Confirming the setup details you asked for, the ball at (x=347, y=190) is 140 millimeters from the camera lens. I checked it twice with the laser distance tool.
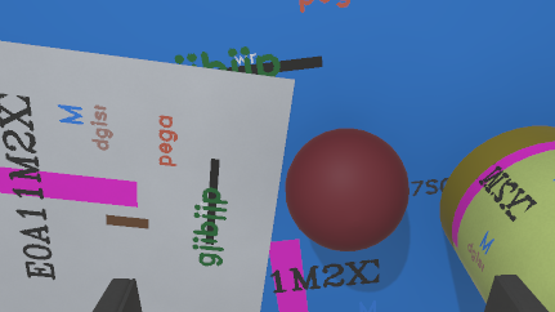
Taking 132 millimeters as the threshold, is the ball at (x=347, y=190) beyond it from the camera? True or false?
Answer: True
